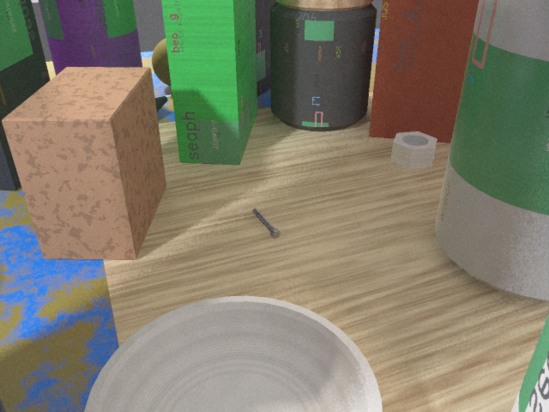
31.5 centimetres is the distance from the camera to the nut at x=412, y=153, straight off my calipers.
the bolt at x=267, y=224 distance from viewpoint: 26.3 centimetres
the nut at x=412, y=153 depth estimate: 31.5 centimetres
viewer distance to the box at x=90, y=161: 21.6 centimetres
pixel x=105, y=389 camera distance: 15.8 centimetres
